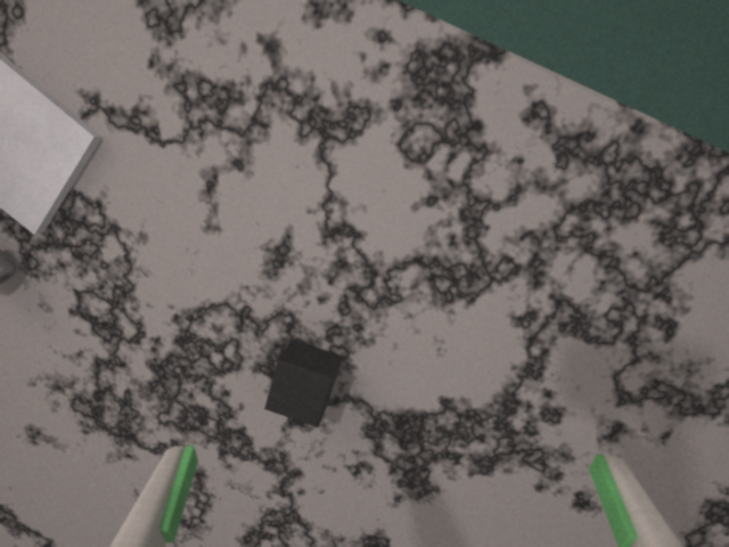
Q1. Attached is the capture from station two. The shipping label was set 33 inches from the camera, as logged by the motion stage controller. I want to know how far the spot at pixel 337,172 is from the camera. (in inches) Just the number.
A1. 10.4

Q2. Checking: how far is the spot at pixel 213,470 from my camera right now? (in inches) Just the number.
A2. 12.7

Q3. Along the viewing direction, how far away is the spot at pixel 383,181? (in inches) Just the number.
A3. 10.3

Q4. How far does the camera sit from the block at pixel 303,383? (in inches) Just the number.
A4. 10.4

